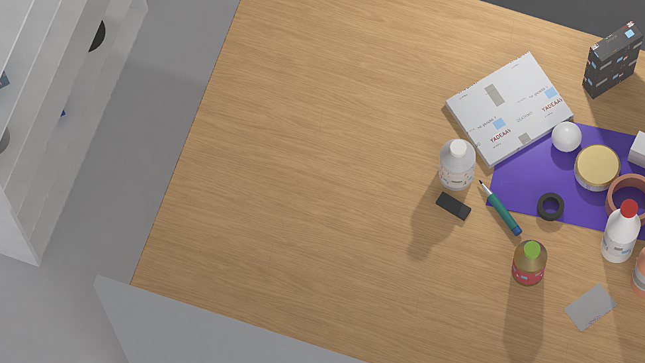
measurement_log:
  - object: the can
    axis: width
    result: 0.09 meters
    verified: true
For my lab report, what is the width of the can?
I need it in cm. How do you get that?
Real size: about 9.0 cm (given)
Answer: 9.0 cm
